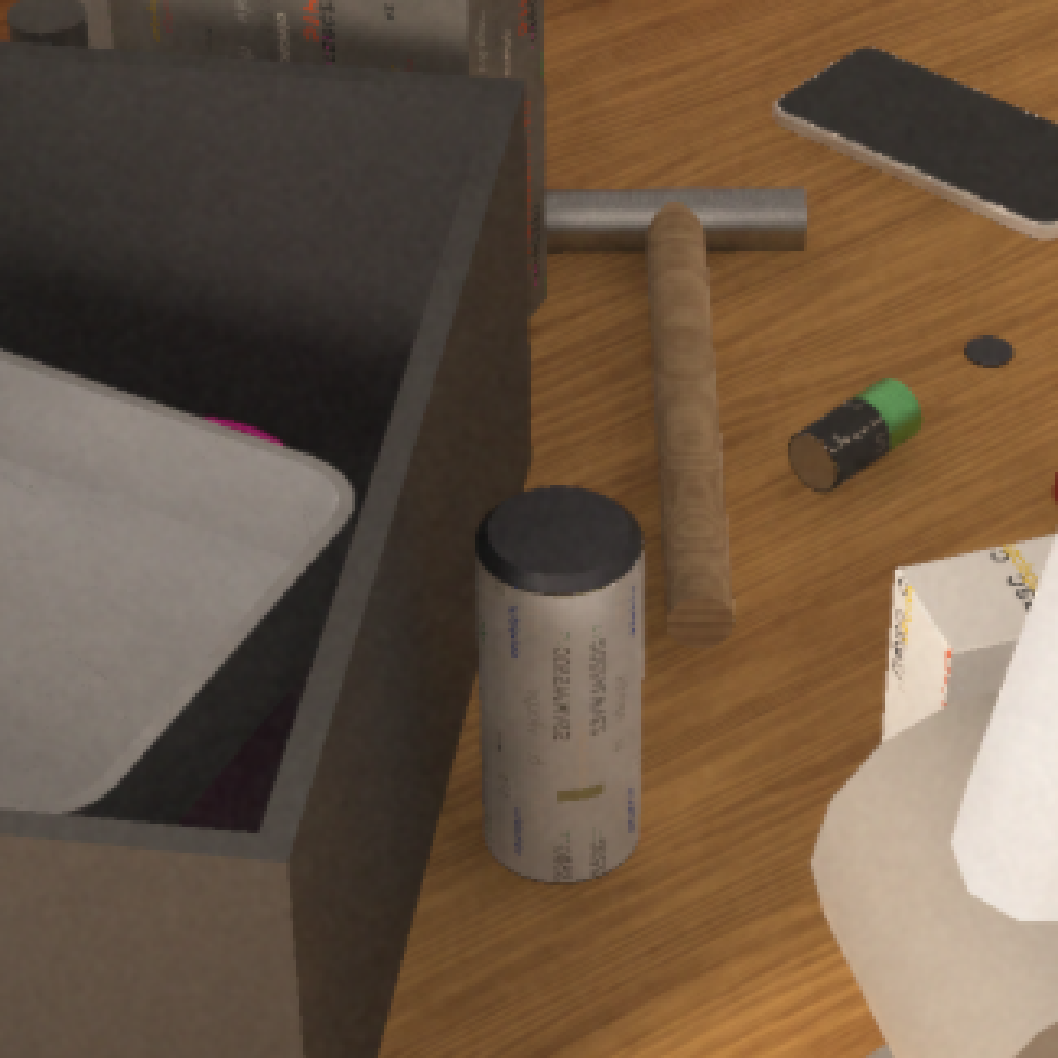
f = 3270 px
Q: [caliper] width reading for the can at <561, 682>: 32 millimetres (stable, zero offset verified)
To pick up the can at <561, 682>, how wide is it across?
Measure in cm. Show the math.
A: Real span = 3.2 cm (as stated)
So the width is 3.2 cm.
